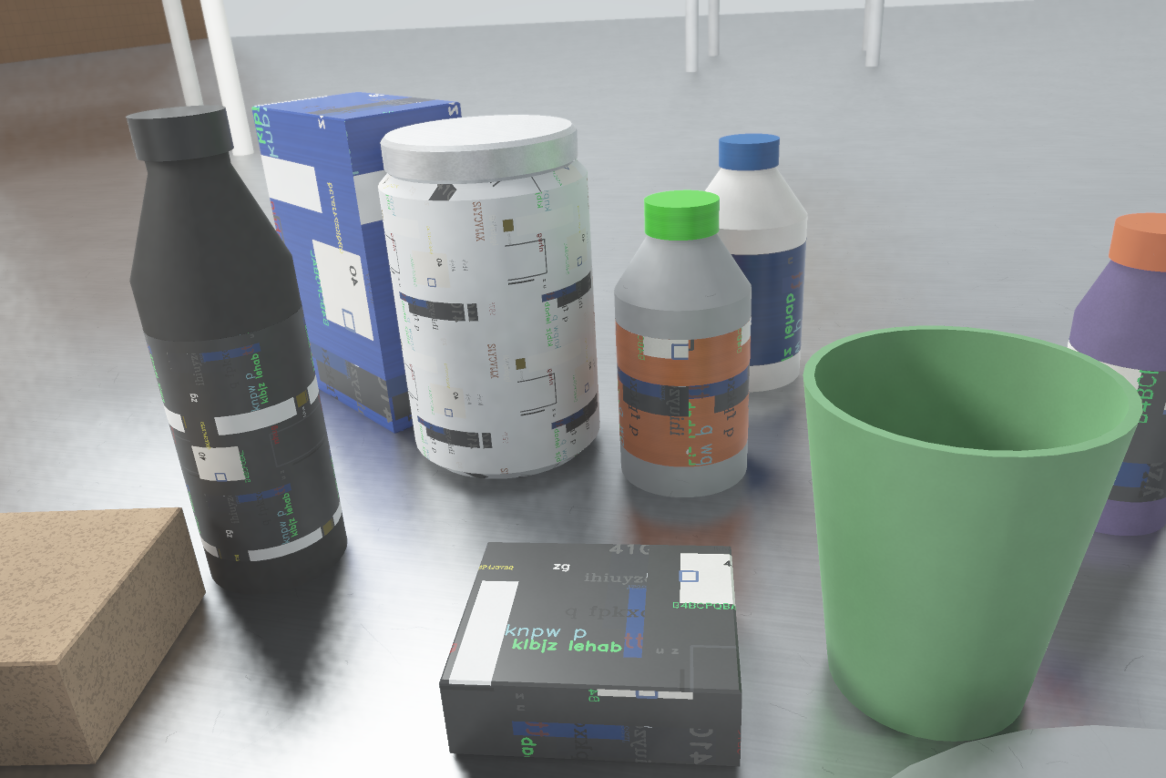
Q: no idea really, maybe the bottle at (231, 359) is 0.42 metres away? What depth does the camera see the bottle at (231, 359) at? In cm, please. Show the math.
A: True size ≈ 5.1 cm
Edge pixels: (153, 366), (305, 325)
Size in the image = √((305 − 153)² + (366 − 325)²) = 157 px
Focal length ≈ 900 px
Depth = focal length × true size ÷ size in the image = 900 × 5.1 ÷ 157 = 29.2 cm
